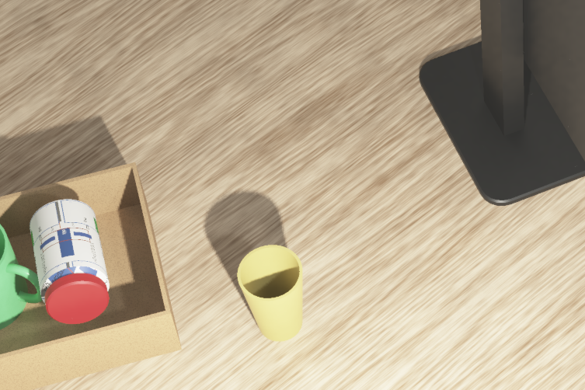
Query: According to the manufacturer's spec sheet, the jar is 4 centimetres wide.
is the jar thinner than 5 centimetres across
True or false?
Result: True.
